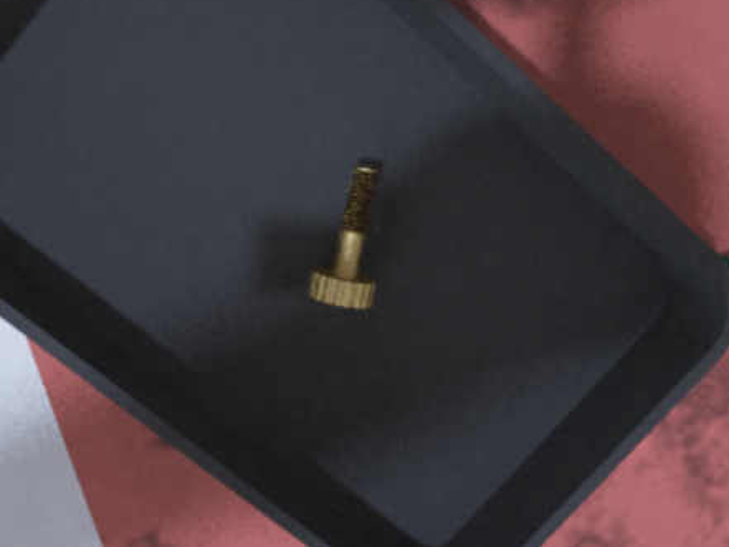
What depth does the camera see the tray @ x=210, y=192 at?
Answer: 244 millimetres
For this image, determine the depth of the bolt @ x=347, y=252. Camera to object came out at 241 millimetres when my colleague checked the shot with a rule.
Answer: 241 millimetres
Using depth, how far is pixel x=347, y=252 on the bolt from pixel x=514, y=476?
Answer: 95 millimetres
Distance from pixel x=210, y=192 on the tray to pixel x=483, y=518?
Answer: 134 millimetres
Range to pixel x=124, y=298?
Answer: 246 millimetres
